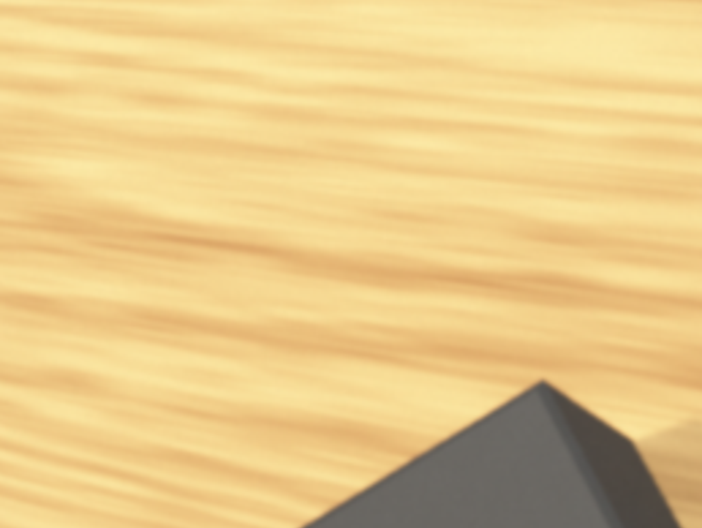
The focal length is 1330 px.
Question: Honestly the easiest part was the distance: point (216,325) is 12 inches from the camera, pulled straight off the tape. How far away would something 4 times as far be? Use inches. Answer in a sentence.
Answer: That comes to 48 inches.

